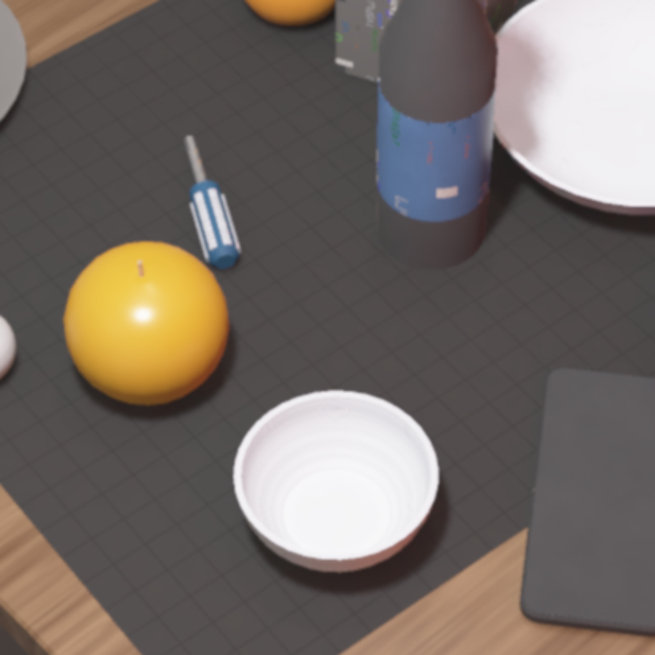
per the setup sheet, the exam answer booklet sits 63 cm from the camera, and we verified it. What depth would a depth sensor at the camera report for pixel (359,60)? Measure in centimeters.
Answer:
roughly 133.2 cm
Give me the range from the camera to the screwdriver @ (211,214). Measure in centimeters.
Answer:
roughly 125.6 cm
